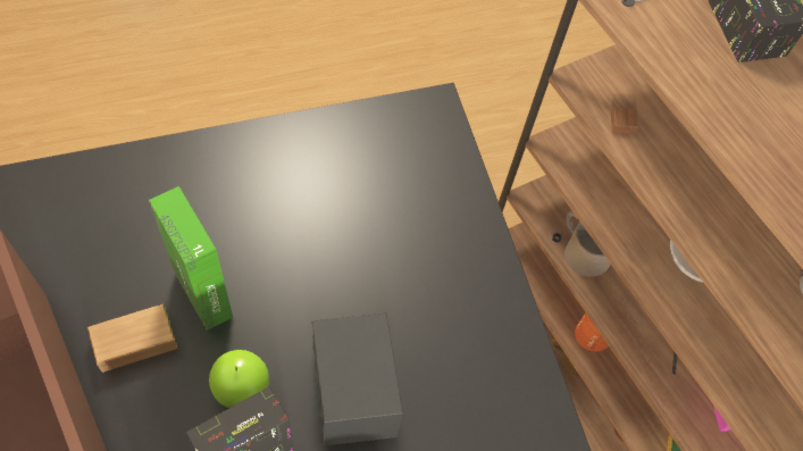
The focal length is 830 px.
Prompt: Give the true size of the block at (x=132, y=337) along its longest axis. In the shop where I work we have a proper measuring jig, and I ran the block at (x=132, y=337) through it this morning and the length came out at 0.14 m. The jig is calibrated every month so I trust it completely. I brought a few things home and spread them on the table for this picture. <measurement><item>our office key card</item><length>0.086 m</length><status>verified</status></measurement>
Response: 0.14 m.

